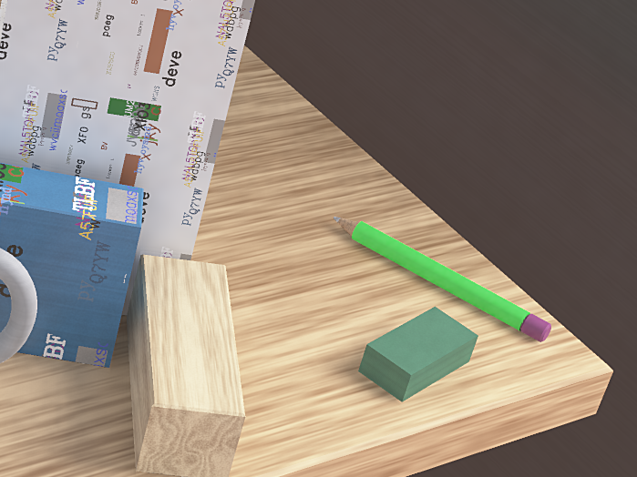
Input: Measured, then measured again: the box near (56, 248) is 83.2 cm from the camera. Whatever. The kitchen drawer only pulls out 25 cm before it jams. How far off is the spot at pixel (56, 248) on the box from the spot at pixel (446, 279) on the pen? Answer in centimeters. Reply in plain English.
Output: Straight line: 22.8 cm.
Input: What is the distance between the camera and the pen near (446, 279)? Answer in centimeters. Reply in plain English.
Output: 97.9 cm.
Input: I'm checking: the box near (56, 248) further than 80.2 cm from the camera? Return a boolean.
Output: true
